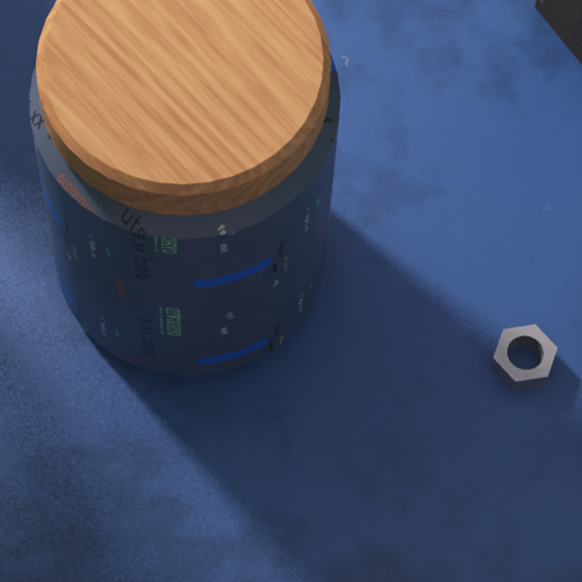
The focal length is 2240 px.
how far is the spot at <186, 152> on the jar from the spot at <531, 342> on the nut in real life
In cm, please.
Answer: 14.8 cm
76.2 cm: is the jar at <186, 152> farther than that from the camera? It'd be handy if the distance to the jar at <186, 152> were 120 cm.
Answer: No
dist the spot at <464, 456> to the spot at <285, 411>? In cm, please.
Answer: 5.2 cm
